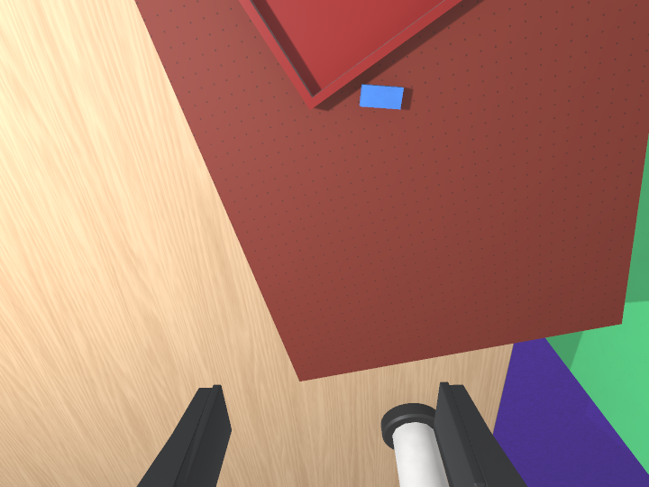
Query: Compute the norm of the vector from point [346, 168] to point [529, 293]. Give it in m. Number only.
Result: 0.266
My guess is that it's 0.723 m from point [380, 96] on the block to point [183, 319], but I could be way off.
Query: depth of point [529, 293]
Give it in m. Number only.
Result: 0.418
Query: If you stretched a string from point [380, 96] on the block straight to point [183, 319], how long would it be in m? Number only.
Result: 0.348
